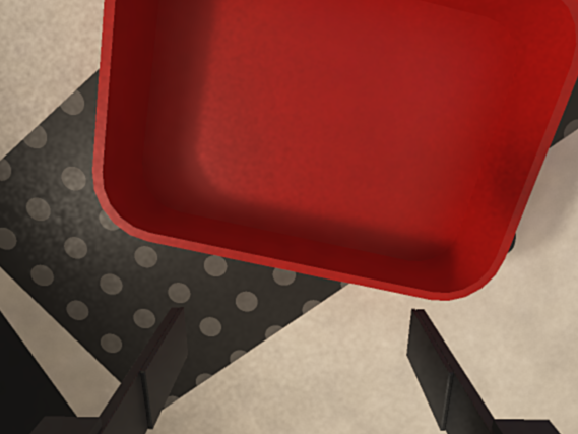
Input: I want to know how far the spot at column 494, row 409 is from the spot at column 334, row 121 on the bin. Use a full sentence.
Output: Going straight from the spot at column 334, row 121 on the bin to the spot at column 494, row 409 covers 13.3 inches.
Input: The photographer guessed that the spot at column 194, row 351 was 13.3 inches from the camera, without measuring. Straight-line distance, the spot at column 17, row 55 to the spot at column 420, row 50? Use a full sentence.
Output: The segment joining the spot at column 17, row 55 and the spot at column 420, row 50 has a length of 12.6 inches.
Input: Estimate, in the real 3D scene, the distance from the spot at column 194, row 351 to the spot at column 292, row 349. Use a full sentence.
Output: The vector from the spot at column 194, row 351 to the spot at column 292, row 349 has a length of 3.8 inches.
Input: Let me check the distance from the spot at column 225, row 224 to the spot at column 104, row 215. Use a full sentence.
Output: Going straight from the spot at column 225, row 224 to the spot at column 104, row 215 covers 4.4 inches.
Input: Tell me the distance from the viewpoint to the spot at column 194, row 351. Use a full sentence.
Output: The range from the camera to the spot at column 194, row 351 is 14.3 inches.
